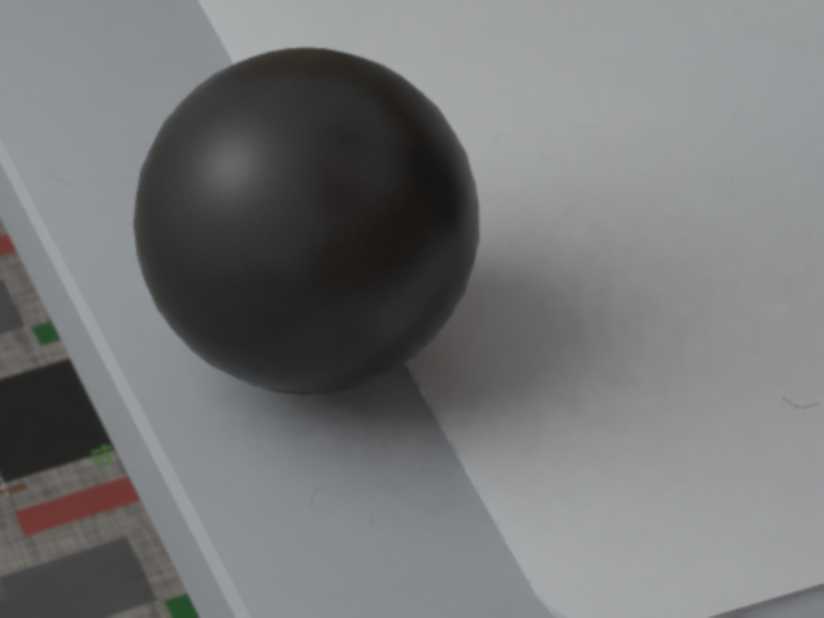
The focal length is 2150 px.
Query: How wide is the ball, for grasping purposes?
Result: The true width of the ball is 65 mm.
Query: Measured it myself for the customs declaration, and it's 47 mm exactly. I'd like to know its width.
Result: The width across the ball works out to 47 mm.
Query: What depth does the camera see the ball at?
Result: The z-distance from the camera to the ball is 277 mm.
